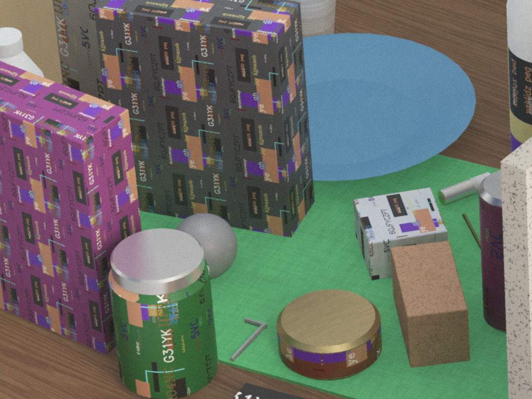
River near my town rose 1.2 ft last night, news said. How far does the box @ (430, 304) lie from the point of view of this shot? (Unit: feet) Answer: The camera is 8.6 ft from the box @ (430, 304).
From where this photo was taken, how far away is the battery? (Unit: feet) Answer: Its depth is about 9.3 ft.
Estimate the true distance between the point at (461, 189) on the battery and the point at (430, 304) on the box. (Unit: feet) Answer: About 0.7 ft.
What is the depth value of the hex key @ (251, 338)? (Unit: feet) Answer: Roughly 8.8 ft.
